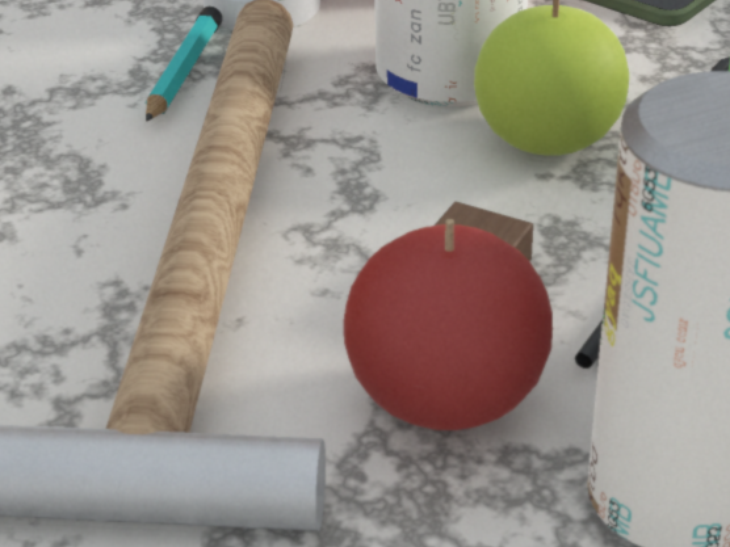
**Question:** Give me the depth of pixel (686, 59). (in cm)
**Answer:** 68.2 cm

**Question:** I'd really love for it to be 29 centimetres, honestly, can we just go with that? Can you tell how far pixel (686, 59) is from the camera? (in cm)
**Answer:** 68.2 cm

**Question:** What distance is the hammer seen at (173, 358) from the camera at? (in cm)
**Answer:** 48.7 cm

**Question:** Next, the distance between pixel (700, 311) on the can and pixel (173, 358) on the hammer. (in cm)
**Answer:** 17.3 cm

